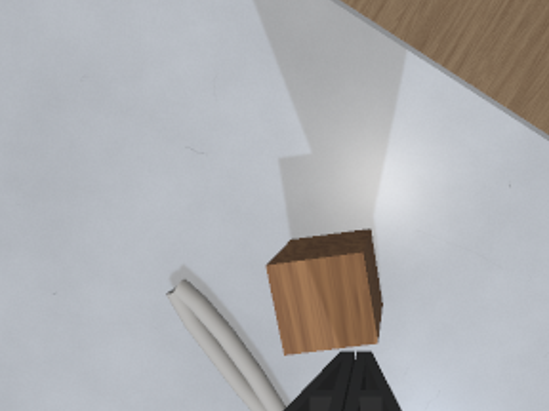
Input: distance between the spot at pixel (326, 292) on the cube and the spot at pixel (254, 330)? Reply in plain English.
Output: Around 0.053 m, point to point.
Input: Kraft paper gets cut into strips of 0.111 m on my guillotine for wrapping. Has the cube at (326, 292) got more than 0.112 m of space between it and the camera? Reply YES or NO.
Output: YES.
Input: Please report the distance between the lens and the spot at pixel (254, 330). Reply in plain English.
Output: Approximately 0.181 m.
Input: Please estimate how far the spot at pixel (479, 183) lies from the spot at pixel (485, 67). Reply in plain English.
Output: They're about 0.737 m apart.
